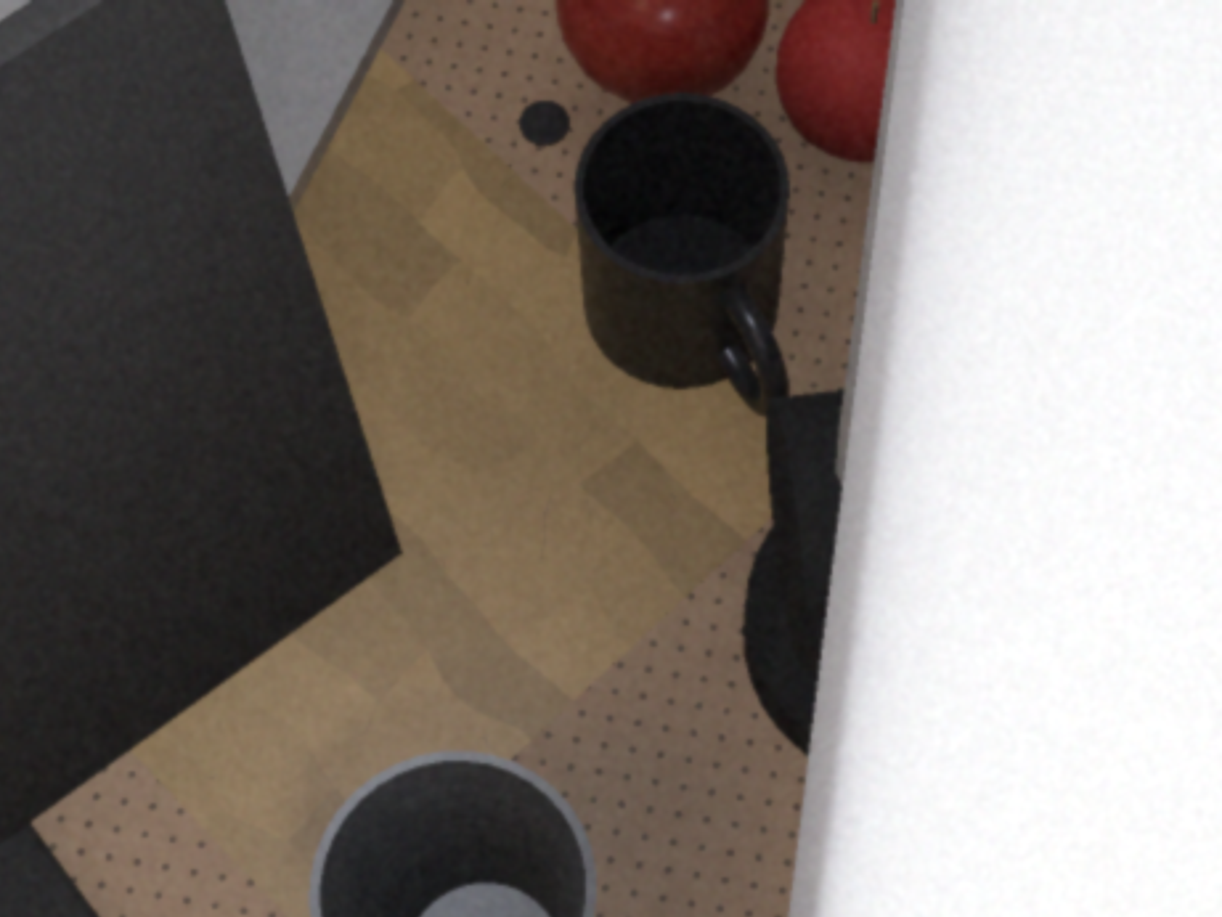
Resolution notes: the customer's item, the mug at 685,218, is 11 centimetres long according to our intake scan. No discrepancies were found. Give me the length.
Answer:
11 centimetres
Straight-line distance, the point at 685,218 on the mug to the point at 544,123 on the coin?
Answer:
~7.1 centimetres
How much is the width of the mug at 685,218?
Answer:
~7.1 centimetres
